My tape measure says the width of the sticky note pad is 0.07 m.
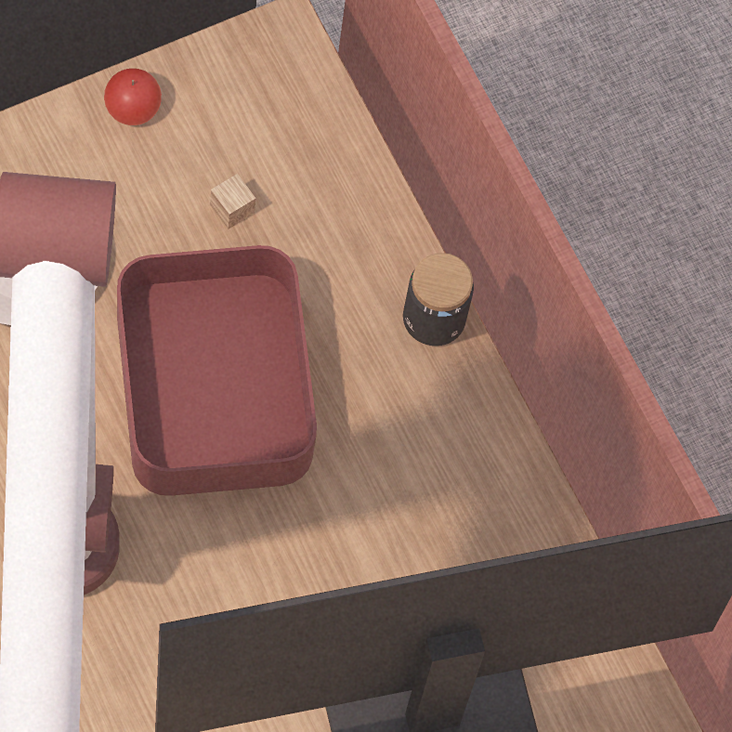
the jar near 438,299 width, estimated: 0.07 m
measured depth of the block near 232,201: 3.82 m
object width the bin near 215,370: 0.21 m
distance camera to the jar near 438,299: 3.7 m
